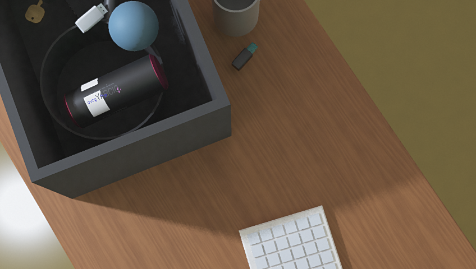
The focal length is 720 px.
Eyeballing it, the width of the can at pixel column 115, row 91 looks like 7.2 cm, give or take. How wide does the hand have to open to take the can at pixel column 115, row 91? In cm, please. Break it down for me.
Distance from the camera ~ 95.7 cm
Opposite edges: (107, 74), (123, 109)
Size in pixels = sqrt((123 - 107)**2 + (109 - 74)**2) = 38 px
True size = distance from the camera * size in pixels / focal length = 95.7 * 38 / 720 = 5.1 cm
